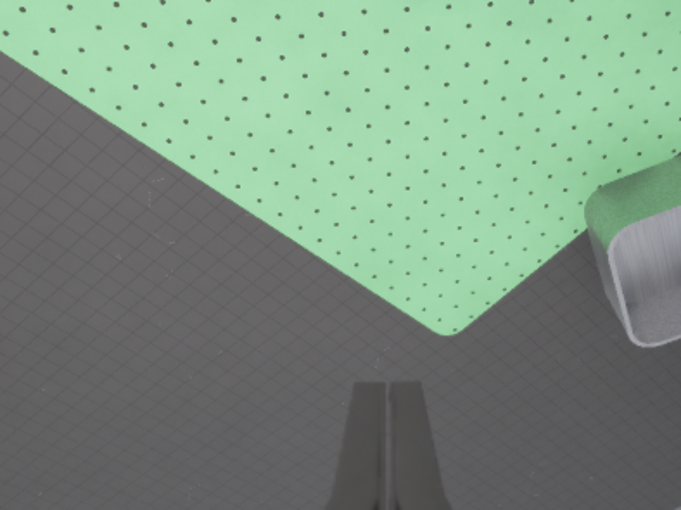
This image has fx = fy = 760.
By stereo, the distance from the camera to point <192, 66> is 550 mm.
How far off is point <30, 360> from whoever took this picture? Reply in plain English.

712 mm from the camera.

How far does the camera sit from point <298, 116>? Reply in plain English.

That's 580 mm.

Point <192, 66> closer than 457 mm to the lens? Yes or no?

No

